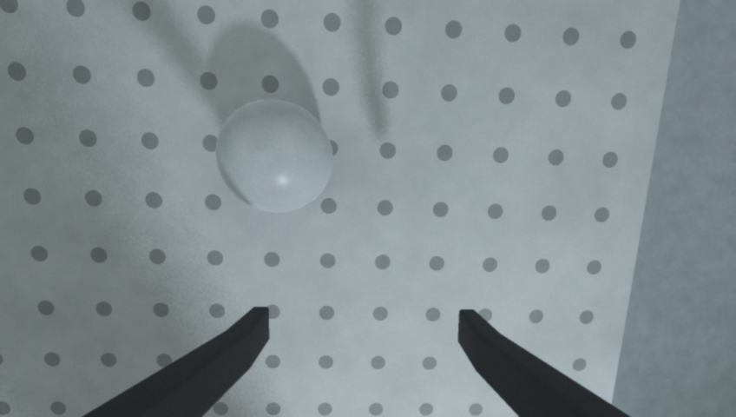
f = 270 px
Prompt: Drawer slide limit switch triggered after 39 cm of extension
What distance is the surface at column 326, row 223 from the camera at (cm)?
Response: 17.4 centimetres

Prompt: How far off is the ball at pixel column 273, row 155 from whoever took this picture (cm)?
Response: 11.2 centimetres

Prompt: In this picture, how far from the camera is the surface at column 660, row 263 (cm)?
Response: 111.4 centimetres

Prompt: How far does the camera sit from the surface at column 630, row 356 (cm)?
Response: 116.5 centimetres

